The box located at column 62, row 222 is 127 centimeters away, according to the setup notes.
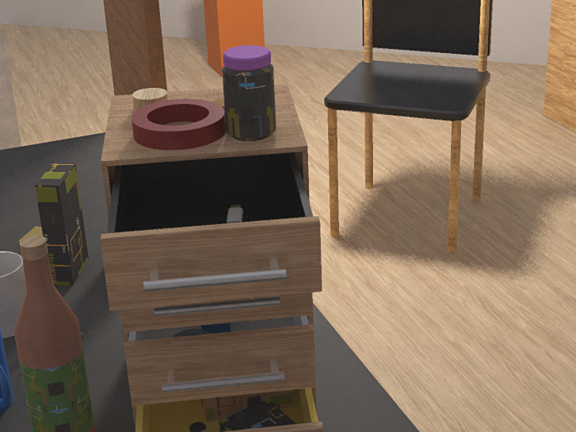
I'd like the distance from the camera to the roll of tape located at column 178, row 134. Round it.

92 centimeters

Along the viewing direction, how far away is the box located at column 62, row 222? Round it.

127 centimeters

